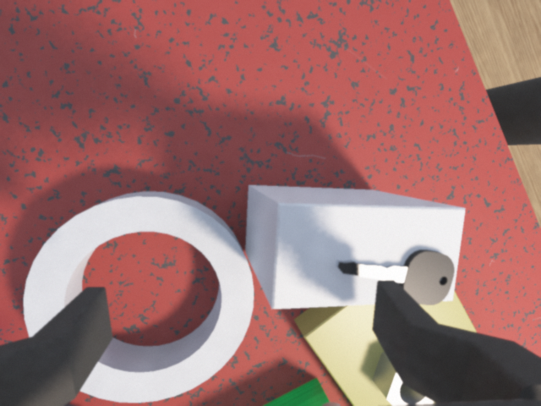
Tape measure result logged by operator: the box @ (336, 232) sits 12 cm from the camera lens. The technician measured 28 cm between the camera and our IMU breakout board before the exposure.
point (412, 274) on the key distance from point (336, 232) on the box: 3.6 cm
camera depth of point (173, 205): 15.6 cm
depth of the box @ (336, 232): 12 cm
